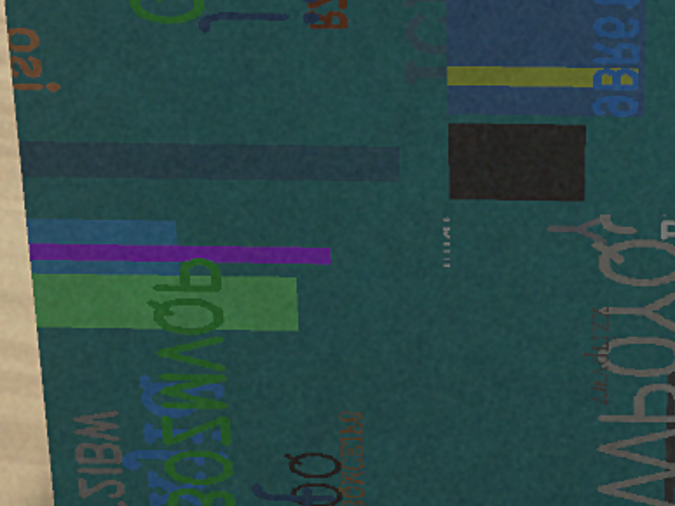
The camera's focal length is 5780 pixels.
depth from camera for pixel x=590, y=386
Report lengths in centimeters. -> 86.4 cm.
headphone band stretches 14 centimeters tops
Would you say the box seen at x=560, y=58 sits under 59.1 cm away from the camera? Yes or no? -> No.
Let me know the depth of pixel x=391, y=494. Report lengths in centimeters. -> 88.6 cm.
